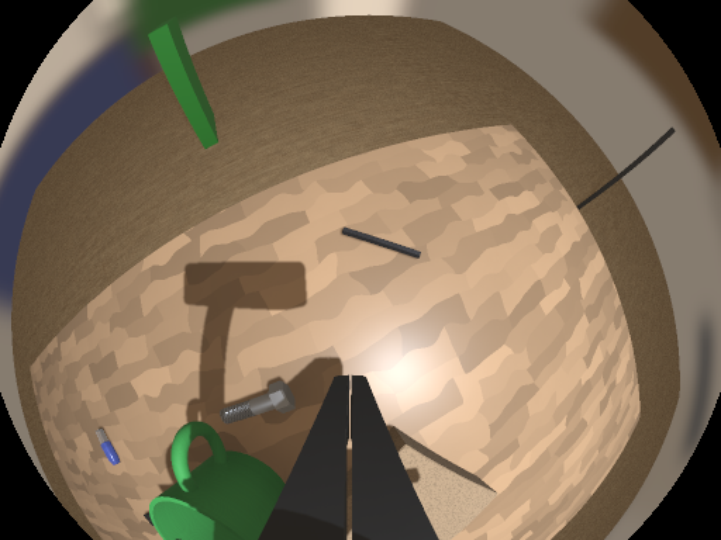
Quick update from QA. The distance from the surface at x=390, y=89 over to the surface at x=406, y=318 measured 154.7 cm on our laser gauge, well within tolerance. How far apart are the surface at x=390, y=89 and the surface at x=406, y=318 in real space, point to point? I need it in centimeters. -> 154.7 cm
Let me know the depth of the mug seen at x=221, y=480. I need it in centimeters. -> 6.4 cm
